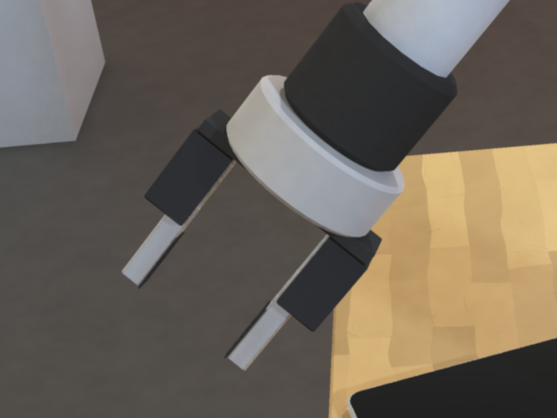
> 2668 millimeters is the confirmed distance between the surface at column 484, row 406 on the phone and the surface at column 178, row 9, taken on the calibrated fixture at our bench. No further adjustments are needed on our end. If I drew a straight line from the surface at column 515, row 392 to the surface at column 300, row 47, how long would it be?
2324 millimeters
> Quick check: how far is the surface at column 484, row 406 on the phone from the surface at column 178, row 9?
2668 millimeters
